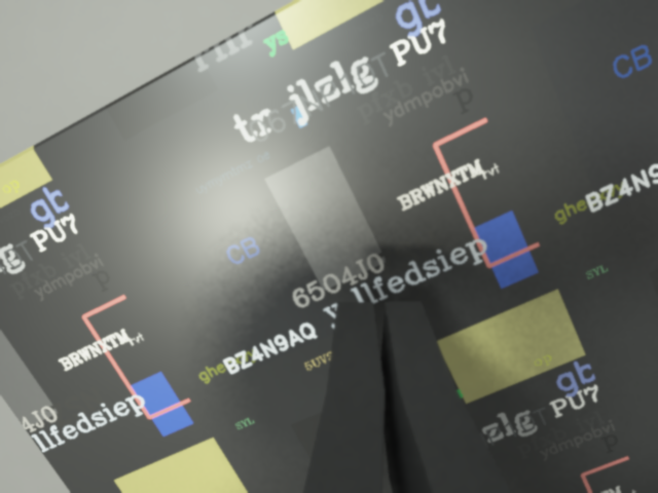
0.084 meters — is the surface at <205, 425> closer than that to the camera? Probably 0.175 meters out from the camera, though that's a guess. no
